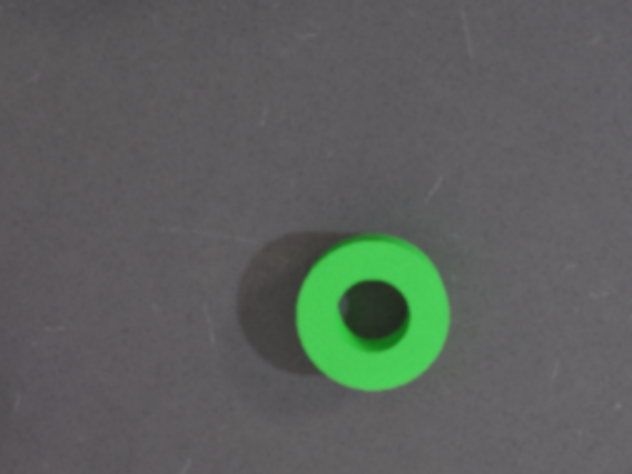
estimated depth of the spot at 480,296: 13 in
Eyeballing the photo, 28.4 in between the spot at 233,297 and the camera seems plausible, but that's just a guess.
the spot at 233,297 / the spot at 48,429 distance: 4.1 in
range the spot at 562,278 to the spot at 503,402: 2.4 in
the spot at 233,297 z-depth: 13.4 in
